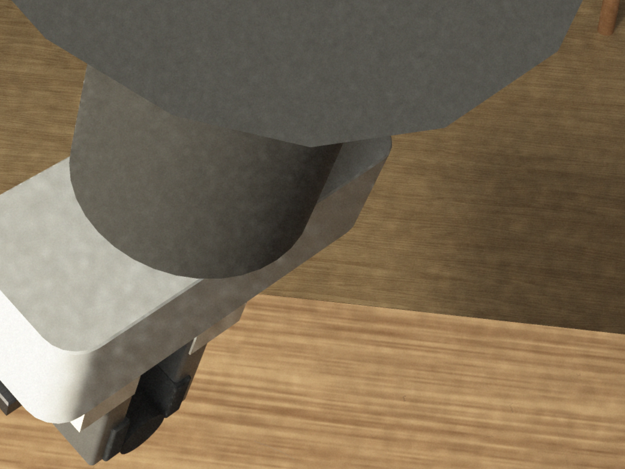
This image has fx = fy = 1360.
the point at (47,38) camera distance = 22 centimetres.
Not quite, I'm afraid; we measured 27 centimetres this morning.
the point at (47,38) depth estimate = 27 centimetres.
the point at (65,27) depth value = 27 centimetres.
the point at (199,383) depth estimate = 99 centimetres.
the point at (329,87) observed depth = 26 centimetres.
